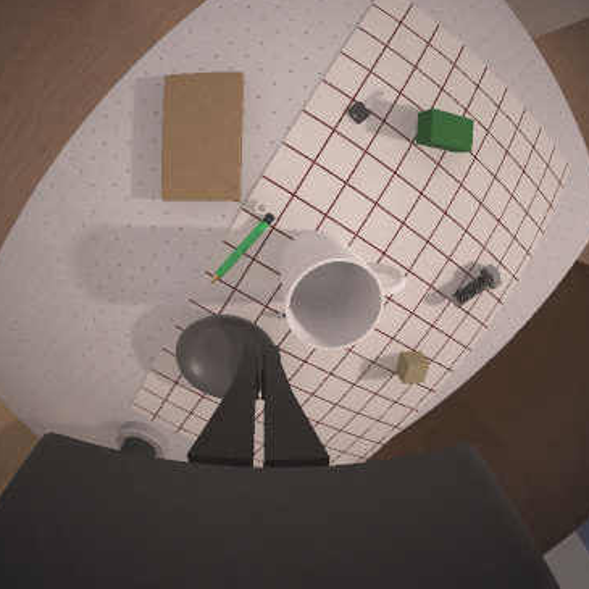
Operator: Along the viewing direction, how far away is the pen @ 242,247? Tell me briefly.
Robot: 13.1 inches or so.
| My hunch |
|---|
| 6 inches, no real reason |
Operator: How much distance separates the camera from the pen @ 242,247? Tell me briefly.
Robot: 13.1 inches, roughly.
